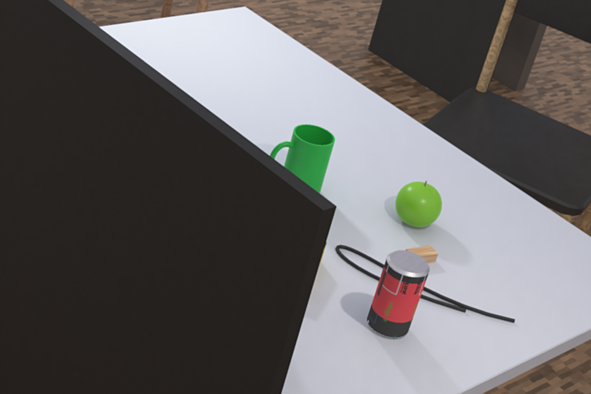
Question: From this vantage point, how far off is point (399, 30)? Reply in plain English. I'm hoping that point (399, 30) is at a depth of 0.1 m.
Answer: In camera coordinates, point (399, 30) has a depth of 4.4 m.

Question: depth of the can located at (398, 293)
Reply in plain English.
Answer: The can located at (398, 293) sits 1.9 m from the camera.

